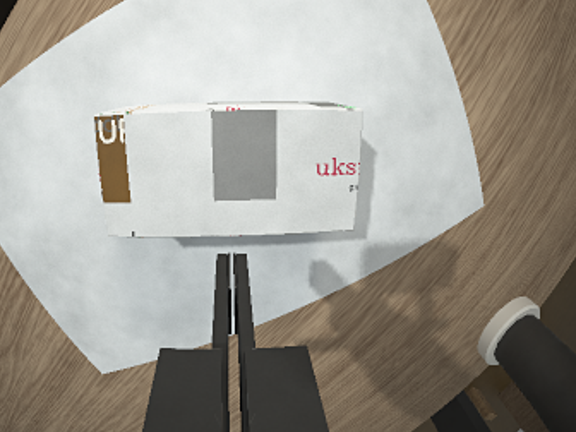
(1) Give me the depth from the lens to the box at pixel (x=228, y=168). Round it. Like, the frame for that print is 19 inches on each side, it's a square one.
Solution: Somewhere near 6 inches.
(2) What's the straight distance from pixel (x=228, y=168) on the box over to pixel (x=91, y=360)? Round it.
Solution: I get 10 inches.
